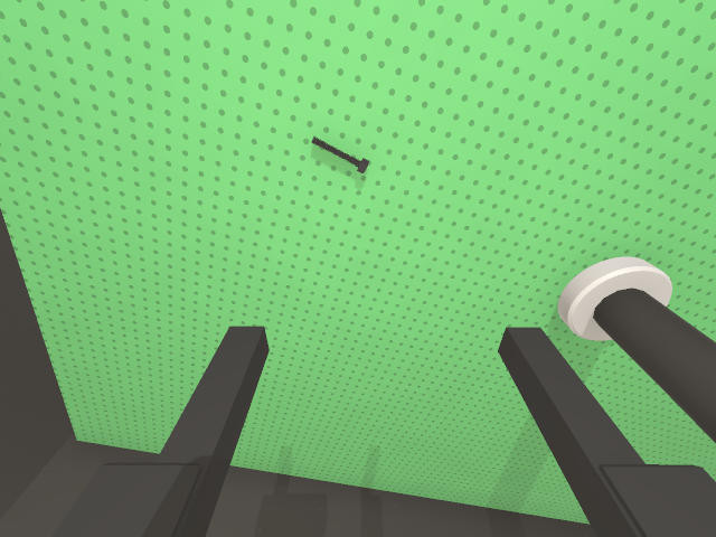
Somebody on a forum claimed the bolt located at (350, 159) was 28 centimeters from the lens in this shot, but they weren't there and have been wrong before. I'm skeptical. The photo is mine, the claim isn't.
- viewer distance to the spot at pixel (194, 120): 22 centimeters
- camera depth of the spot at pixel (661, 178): 23 centimeters
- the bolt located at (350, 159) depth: 22 centimeters
